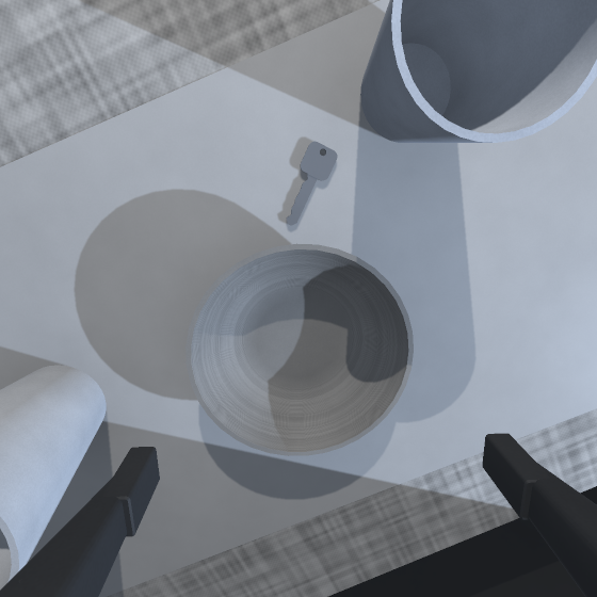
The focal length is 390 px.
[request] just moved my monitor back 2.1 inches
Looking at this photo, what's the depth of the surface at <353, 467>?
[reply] Roughly 11.4 inches
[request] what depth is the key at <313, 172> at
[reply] Roughly 9.1 inches
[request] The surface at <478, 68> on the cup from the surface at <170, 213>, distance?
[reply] Roughly 7.2 inches
